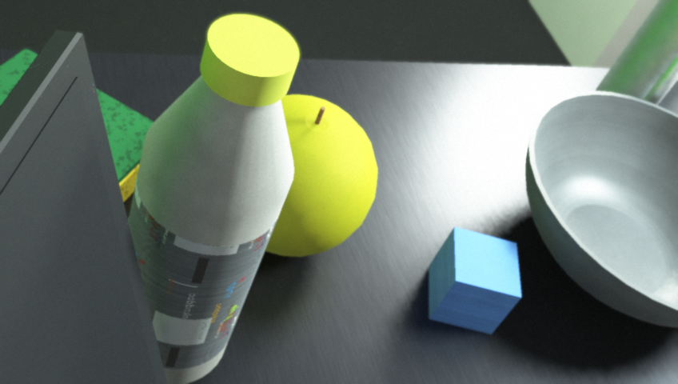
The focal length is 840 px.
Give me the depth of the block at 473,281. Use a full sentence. The z-distance from the camera to the block at 473,281 is 42.5 cm.
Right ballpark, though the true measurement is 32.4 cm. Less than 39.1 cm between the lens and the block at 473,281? yes
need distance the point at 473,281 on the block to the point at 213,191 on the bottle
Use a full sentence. Between the point at 473,281 on the block and the point at 213,191 on the bottle, the distance is 14 cm.
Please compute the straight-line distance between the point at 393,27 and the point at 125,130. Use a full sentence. Between the point at 393,27 and the point at 125,130, the distance is 139.2 cm.
